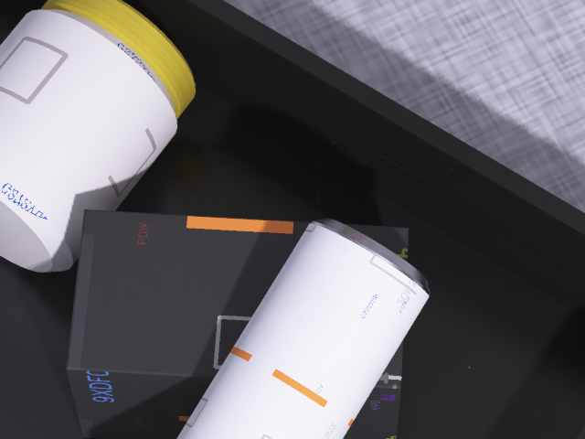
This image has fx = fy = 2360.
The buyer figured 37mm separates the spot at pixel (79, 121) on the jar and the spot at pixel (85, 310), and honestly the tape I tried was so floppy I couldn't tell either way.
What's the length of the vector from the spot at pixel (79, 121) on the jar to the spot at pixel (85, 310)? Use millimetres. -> Approx. 84mm
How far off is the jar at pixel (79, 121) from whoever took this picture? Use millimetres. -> Approx. 954mm
